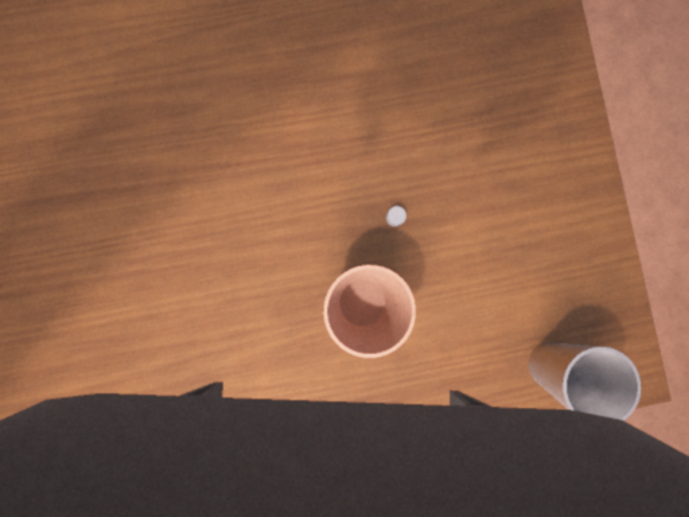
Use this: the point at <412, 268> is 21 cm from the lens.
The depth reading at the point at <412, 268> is 21 cm.
